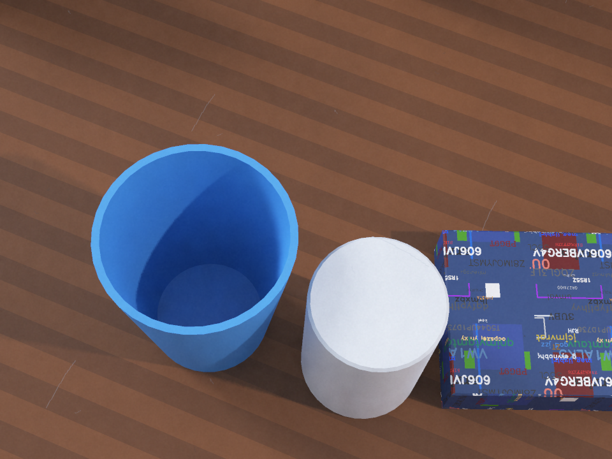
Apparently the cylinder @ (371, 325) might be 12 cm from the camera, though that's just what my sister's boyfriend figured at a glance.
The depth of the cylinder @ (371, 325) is 36.2 cm.
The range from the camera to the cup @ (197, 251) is 44.2 cm.
